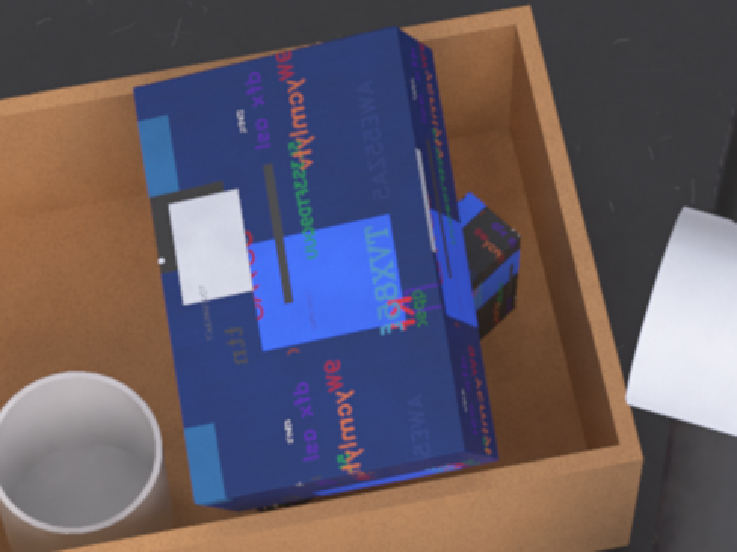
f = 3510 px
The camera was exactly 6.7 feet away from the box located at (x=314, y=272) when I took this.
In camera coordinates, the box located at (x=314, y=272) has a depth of 6.7 feet.
